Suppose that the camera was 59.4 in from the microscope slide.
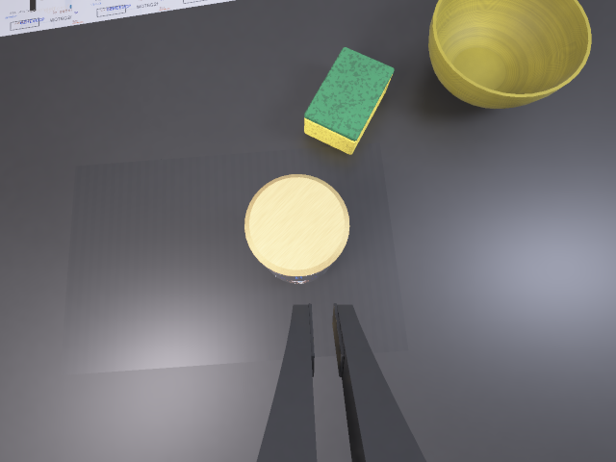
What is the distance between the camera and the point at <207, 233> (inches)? Approx. 13.2 in
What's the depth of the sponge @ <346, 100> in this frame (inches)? Approx. 12.9 in
